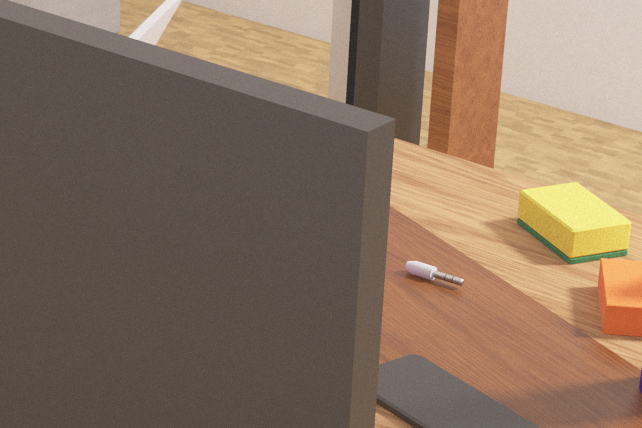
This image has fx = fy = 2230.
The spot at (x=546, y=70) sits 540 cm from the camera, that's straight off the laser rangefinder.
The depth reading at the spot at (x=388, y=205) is 102 cm.
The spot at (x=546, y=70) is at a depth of 540 cm.
